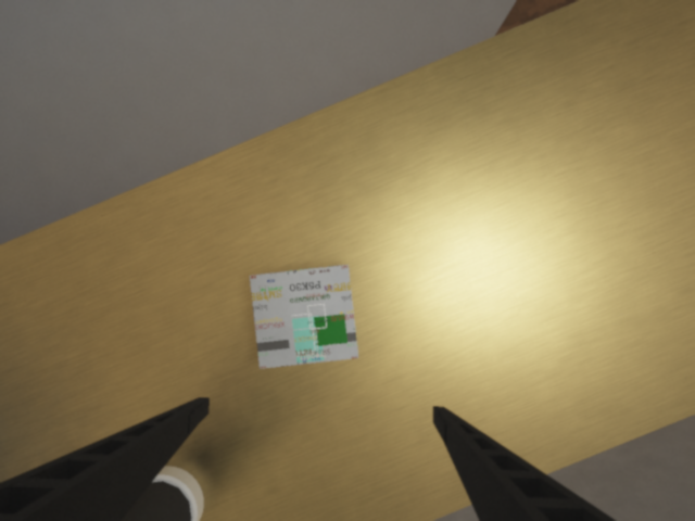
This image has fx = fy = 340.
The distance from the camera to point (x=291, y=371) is 16.6 in.
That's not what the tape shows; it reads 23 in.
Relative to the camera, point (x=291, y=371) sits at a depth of 23 in.
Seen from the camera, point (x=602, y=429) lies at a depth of 22.6 in.
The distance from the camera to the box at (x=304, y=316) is 21.2 in.
